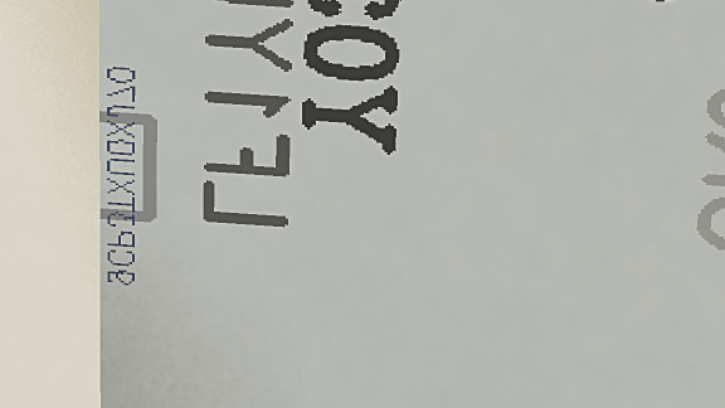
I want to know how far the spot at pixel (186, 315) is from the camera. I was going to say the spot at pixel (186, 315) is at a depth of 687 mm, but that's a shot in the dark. 616 mm
